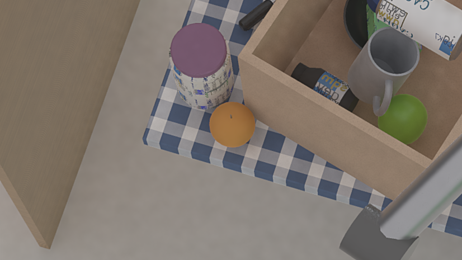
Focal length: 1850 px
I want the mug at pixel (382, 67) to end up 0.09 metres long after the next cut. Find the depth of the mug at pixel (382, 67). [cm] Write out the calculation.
True size ≈ 10.8 cm
Edges: (361, 99), (404, 34)
Size in pixels = √((404 - 361)² + (99 - 34)²) = 78 px
Distance = focal length × true size / size in pixels = 1850 × 10.8 / 78 = 256.2 cm
